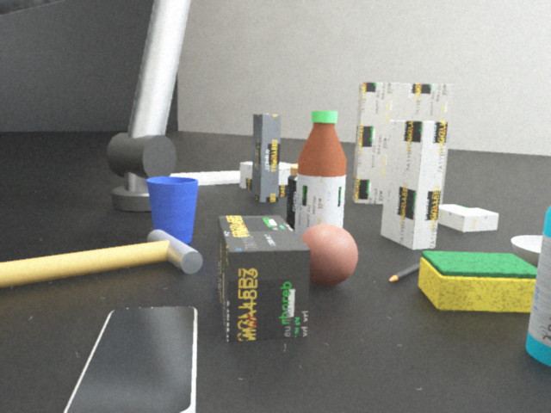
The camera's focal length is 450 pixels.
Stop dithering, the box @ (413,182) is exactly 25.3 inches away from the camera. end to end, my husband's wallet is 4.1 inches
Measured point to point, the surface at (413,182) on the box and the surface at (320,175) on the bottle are 7 inches apart.
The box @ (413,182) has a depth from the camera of 25.3 inches.
